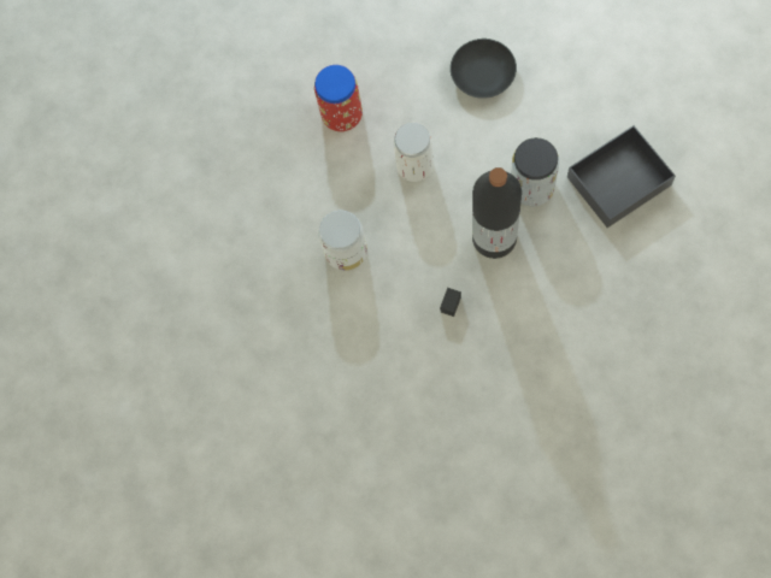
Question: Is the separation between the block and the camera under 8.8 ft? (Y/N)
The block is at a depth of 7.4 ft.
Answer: Y

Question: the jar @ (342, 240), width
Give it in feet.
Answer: 0.3 ft

